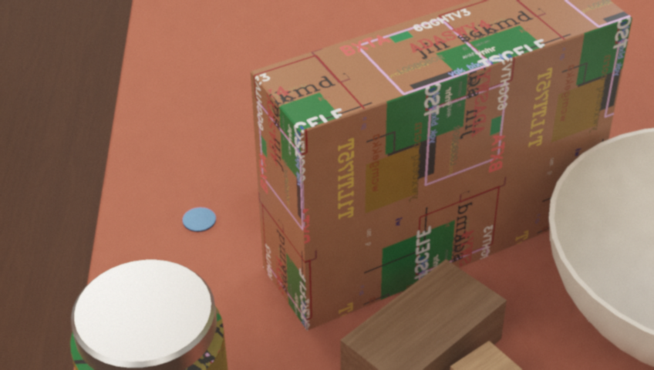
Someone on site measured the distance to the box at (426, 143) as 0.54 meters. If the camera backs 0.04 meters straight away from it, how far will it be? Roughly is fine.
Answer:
That comes to 0.58 meters.
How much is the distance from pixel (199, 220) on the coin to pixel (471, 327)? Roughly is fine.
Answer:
0.17 meters
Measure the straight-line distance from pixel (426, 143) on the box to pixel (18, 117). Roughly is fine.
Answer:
It comes to 1.45 meters.
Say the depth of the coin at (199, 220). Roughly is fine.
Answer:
That's 0.64 meters.
